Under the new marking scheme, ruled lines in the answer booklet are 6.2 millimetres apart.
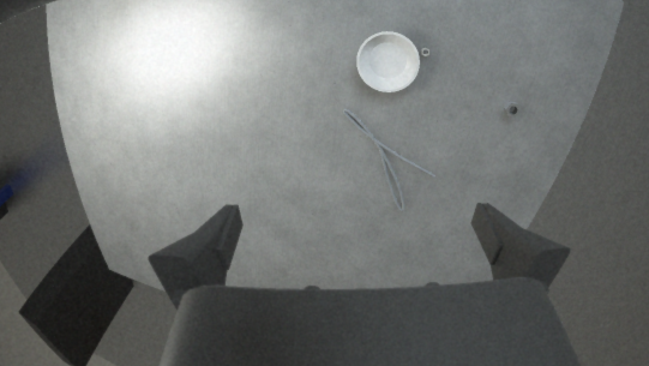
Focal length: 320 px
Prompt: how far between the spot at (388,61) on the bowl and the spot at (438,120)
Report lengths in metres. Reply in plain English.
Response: Roughly 0.104 metres in a straight line.

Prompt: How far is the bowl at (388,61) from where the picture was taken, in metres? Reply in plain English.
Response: Maybe 0.366 metres.

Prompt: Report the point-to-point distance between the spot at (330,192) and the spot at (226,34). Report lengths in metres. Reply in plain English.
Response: I get 0.278 metres.

